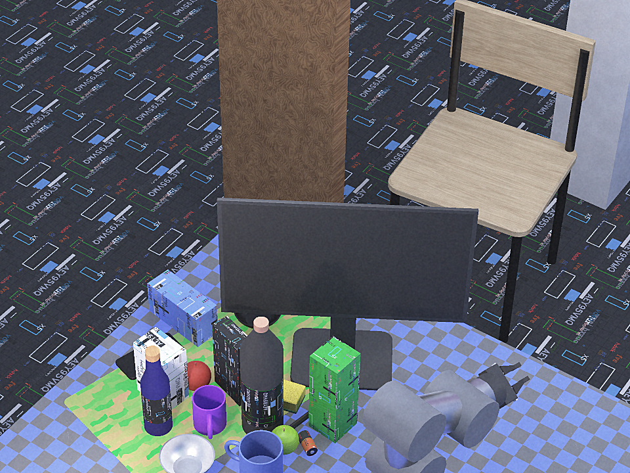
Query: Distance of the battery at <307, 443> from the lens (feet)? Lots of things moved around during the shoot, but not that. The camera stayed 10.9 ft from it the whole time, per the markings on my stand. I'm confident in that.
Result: 10.9 ft
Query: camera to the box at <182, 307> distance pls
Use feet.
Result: 11.5 ft
